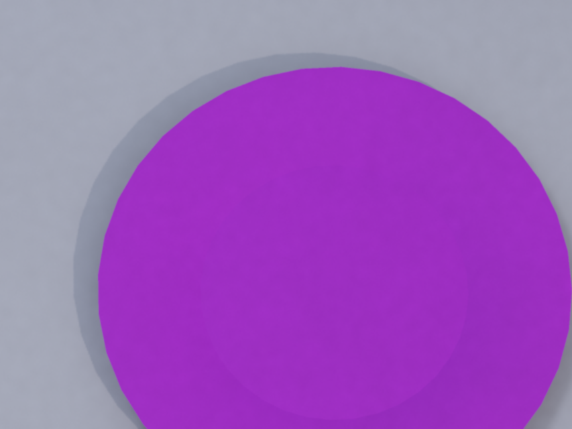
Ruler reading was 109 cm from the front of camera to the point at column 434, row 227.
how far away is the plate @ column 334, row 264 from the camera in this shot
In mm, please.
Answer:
About 1083 mm.
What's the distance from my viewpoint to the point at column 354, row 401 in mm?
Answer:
About 1054 mm.
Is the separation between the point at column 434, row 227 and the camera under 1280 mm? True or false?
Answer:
True.
